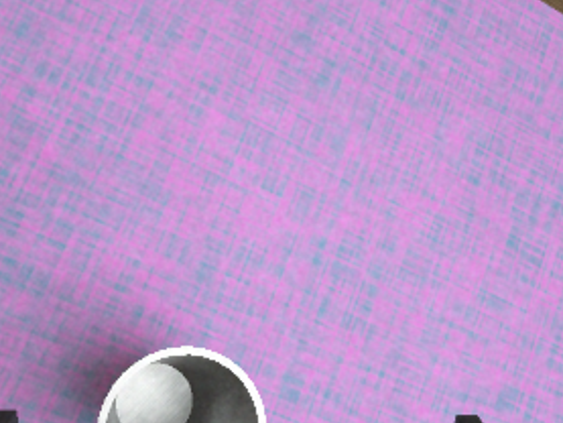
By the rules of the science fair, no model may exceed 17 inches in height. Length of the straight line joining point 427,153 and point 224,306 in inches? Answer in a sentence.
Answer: A straight line from point 427,153 to point 224,306 would be 6.9 inches long.
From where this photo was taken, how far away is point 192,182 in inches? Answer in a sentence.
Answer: Along the camera's viewing axis, point 192,182 is 14.1 inches out.
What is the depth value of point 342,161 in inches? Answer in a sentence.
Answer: Measured from the camera, point 342,161 is 15.5 inches away.
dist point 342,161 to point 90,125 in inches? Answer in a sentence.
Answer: In the real scene, point 342,161 and point 90,125 are separated by 6.3 inches, point to point.
